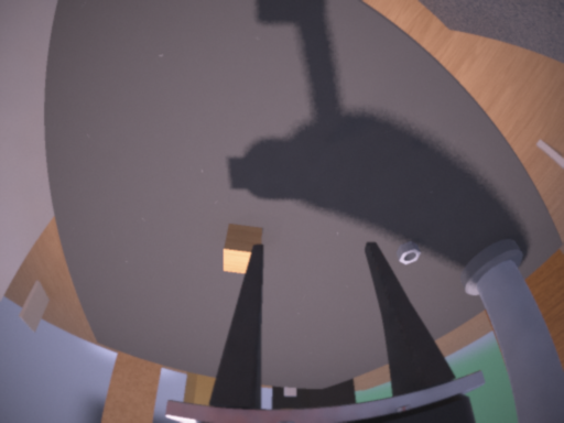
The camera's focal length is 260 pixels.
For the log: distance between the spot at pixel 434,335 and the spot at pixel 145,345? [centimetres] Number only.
56.8
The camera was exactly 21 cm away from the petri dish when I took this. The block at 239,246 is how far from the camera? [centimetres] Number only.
18.7
